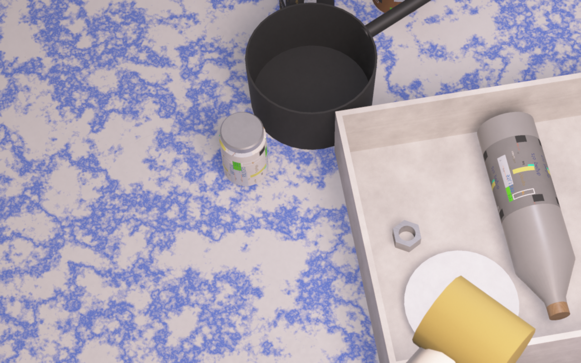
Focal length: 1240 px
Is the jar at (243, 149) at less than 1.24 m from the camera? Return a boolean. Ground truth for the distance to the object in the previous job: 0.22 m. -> False
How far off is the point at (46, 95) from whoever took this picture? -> The point at (46, 95) is at a depth of 1.98 m.
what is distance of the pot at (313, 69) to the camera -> Measured from the camera, the pot at (313, 69) is 1.99 m away.
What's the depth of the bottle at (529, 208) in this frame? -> The camera depth at the bottle at (529, 208) is 1.77 m.
